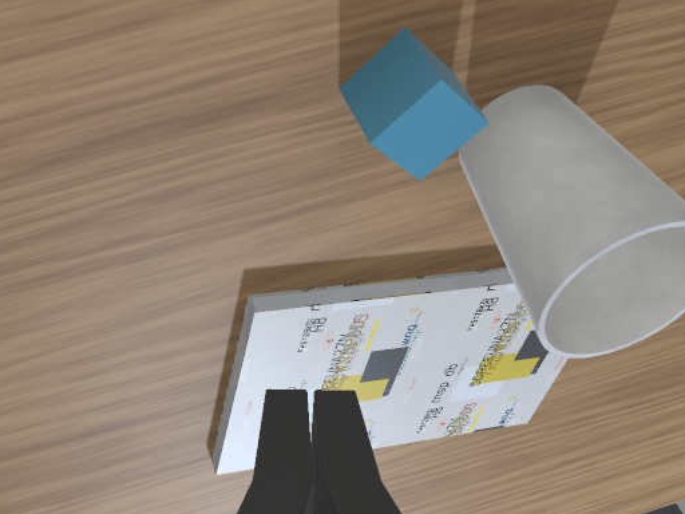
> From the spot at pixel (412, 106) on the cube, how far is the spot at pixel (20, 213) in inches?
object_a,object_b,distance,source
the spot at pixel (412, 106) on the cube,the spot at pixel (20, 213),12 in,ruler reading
12
